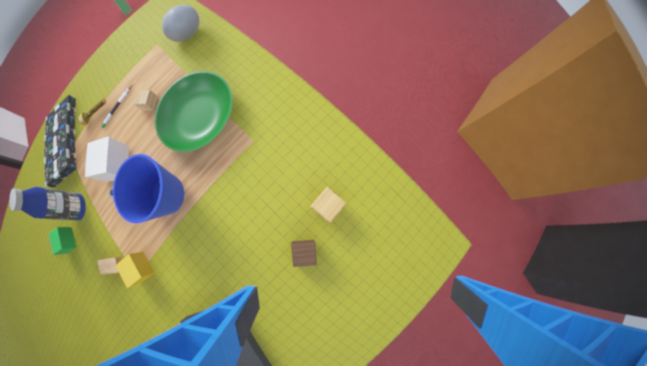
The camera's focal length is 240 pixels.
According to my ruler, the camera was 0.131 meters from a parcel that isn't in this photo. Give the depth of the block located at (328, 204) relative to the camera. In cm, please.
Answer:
27.9
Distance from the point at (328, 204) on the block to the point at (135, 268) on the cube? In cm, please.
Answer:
27.2
